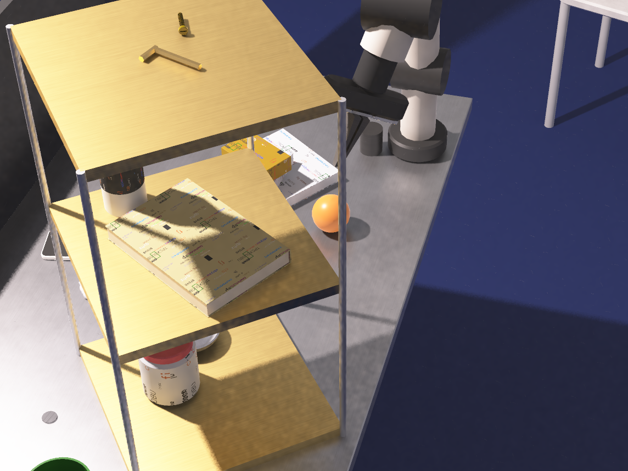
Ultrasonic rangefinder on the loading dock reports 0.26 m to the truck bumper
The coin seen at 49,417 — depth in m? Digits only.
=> 1.79
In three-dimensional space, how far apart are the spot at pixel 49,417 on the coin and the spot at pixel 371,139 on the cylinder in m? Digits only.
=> 0.79
